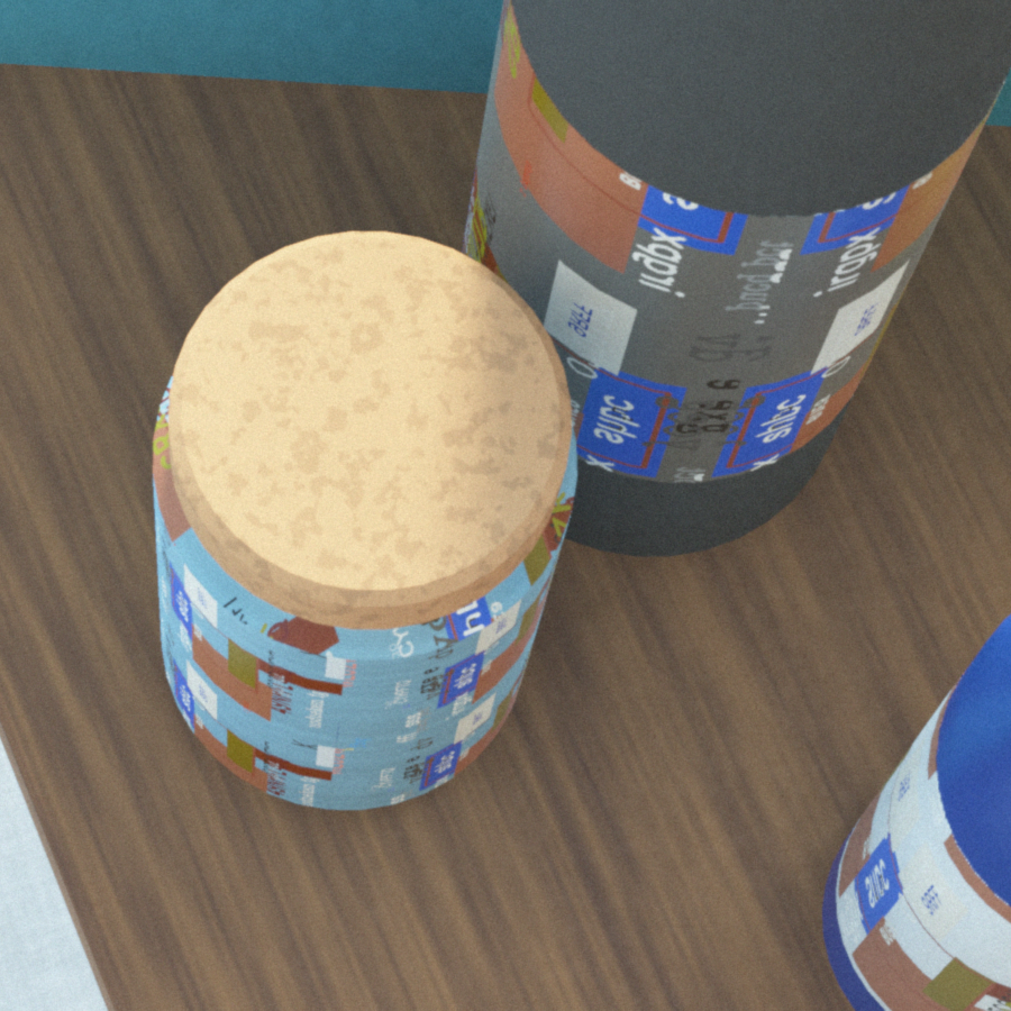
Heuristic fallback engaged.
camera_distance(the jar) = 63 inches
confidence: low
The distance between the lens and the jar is 20 inches.
